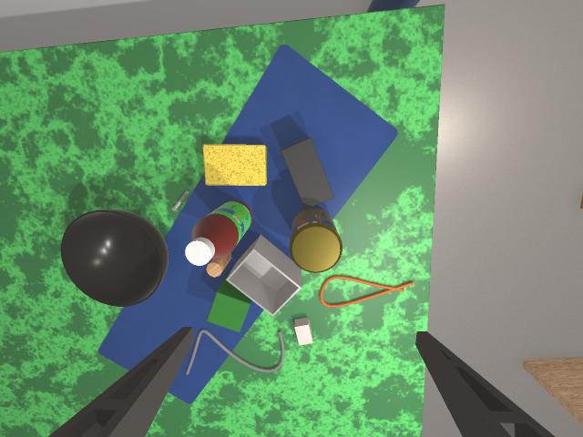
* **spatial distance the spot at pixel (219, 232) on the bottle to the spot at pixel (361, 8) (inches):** 25
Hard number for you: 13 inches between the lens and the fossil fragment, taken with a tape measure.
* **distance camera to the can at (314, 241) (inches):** 14
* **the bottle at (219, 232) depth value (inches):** 13
